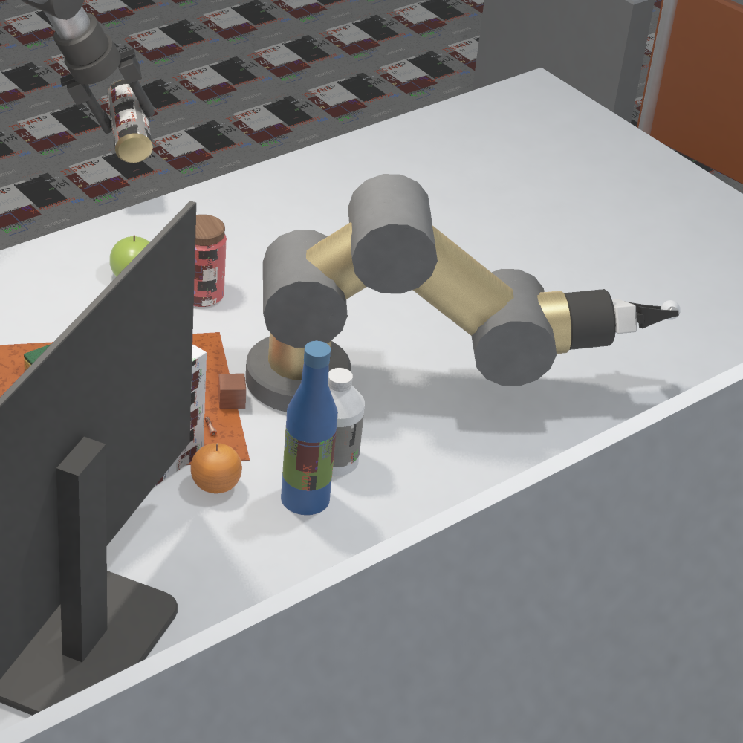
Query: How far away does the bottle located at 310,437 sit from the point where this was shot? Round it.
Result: About 213cm
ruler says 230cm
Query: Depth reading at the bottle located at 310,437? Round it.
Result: 230cm
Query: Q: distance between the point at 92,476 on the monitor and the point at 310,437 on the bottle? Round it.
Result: About 38cm
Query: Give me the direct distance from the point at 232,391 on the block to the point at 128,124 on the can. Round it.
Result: About 52cm
